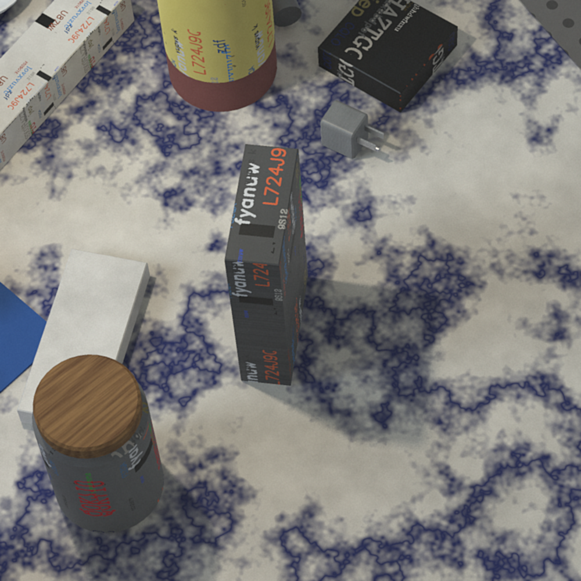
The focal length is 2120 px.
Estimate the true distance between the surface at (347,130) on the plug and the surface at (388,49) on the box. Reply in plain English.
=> ~0.3 ft
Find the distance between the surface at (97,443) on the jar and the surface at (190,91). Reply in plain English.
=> The distance is about 1.3 ft.
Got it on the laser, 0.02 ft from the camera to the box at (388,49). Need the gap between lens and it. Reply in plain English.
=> About 5.5 ft, going by the photo. Is 0.02 ft a typo?
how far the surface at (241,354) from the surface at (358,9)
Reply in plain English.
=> 1.1 ft
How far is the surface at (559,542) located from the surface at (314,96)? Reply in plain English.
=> The distance is about 1.4 ft.
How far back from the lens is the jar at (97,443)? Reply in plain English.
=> Looks like 4.6 ft.
